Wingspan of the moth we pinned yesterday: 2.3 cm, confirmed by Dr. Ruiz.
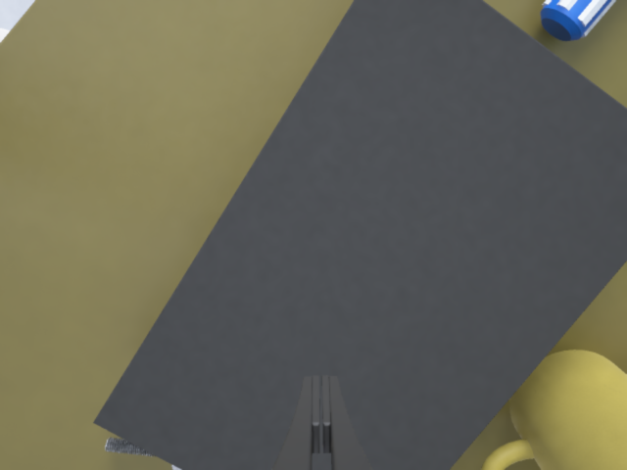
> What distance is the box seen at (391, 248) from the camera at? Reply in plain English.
Its depth is about 21 cm.
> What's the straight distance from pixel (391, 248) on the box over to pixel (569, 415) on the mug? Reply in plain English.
Around 12.5 cm, point to point.
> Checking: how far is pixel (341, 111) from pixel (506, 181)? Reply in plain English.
Around 7.4 cm.
